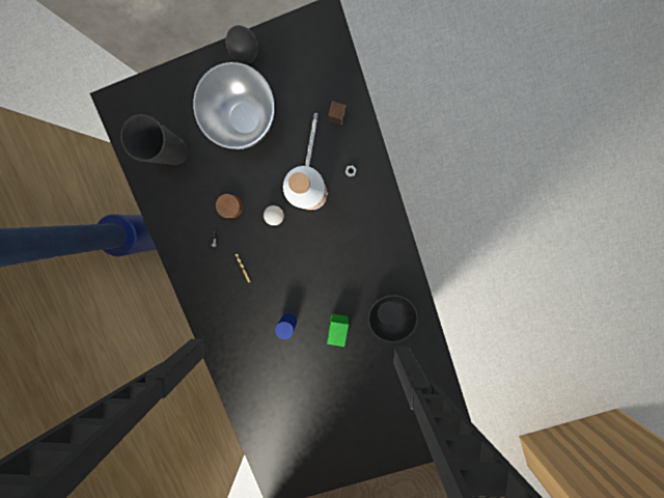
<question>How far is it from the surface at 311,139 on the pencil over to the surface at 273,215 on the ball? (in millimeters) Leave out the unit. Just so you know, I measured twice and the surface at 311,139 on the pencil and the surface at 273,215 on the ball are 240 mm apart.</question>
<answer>240</answer>
